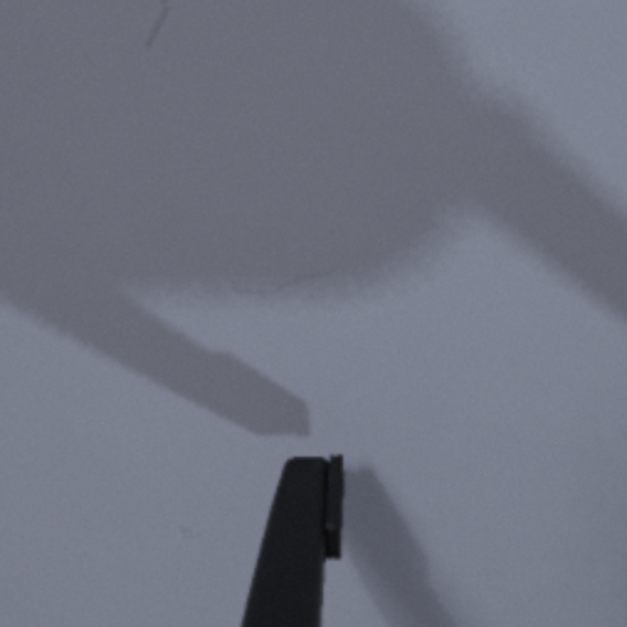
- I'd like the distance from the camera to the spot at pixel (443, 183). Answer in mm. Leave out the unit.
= 139
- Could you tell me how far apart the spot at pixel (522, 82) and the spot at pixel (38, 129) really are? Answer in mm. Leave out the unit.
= 65
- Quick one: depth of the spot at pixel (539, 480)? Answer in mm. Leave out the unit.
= 164
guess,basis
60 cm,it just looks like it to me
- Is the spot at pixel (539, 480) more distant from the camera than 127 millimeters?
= yes
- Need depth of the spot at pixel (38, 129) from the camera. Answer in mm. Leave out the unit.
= 140
